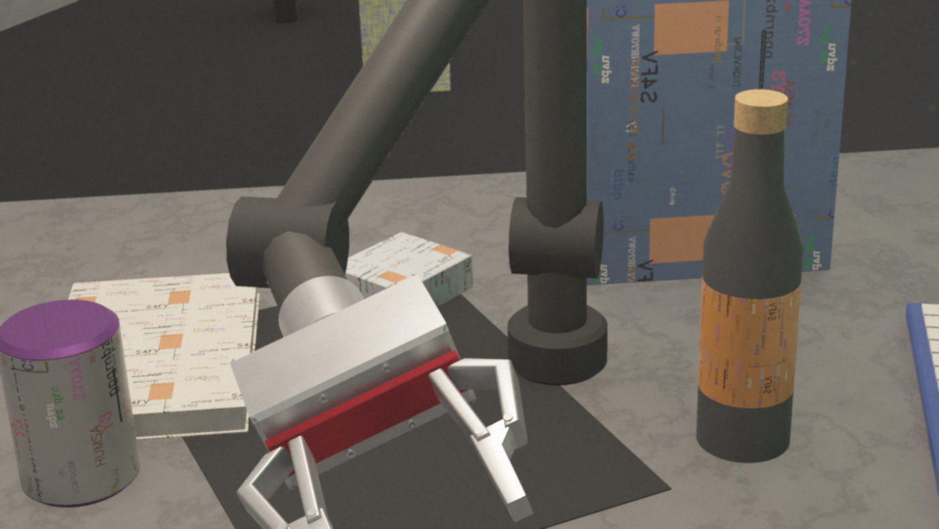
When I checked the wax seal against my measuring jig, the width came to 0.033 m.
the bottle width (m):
0.059
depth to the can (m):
0.896
